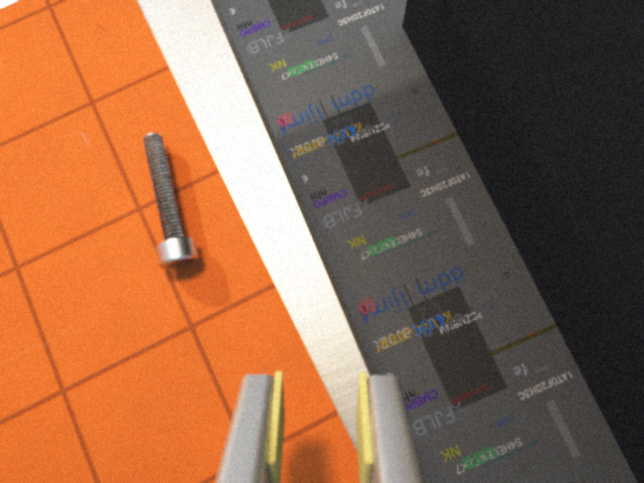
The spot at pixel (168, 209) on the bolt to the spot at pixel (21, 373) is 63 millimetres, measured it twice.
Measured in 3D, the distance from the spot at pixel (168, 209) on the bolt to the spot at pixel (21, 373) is 63 millimetres.
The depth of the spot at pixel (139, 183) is 169 millimetres.
